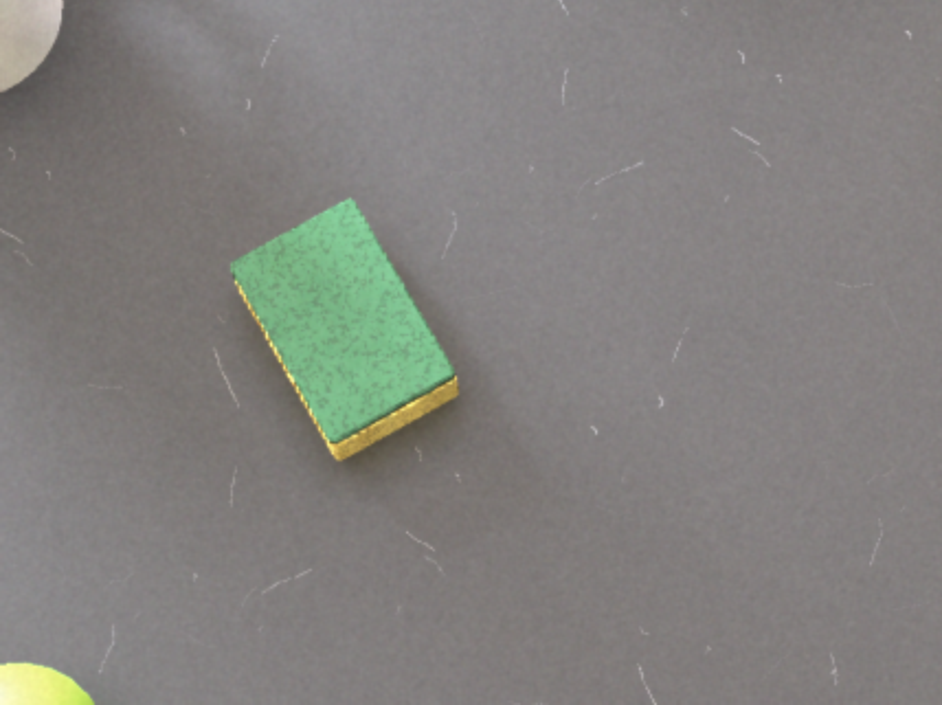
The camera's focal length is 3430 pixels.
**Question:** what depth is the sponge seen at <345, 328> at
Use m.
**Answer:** 1.34

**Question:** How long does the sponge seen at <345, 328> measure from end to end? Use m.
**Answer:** 0.09

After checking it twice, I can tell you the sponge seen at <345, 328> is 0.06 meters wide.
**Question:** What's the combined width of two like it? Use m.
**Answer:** 0.12

